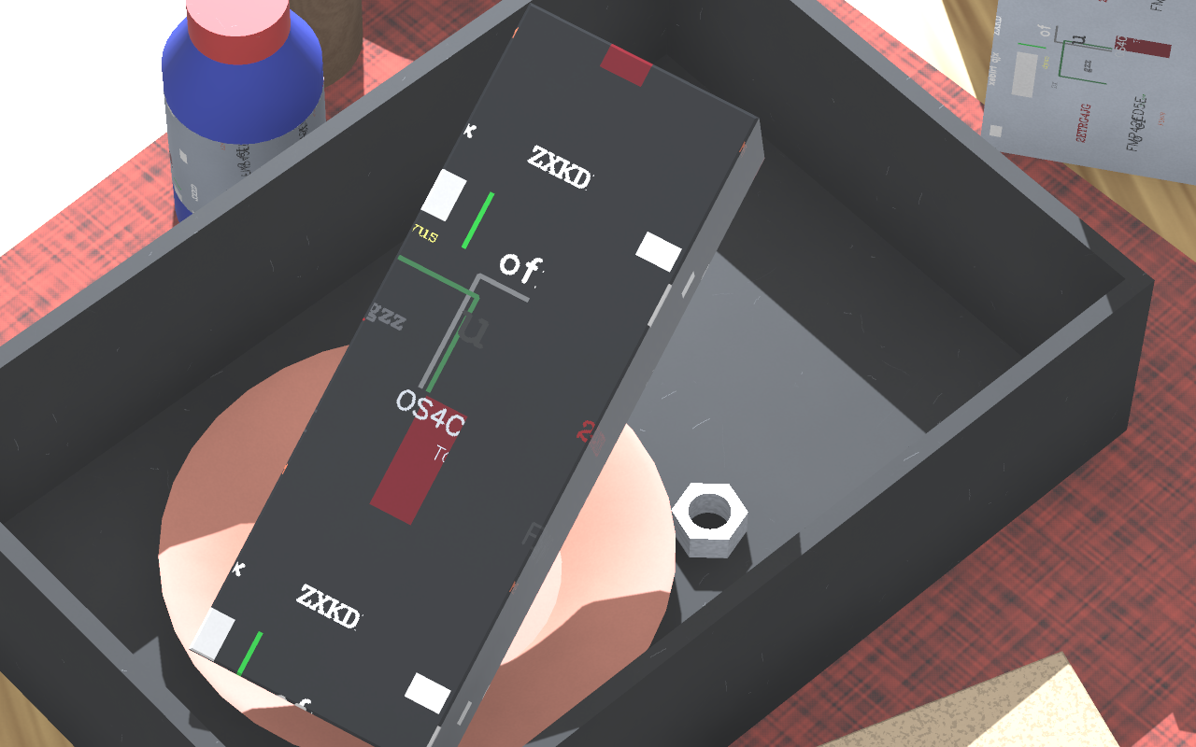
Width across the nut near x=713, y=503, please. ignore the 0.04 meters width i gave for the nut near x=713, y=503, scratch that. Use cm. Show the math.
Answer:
Depth ≈ 137.3 cm
Opposite edges: (672, 519), (746, 521)
Apparent size = √((746 - 672)² + (521 - 519)²) = 74 px
Focal length ≈ 4750 px
Physical size = depth × apparent size / focal length = 137.3 × 74 / 4750 = 2.1 cm
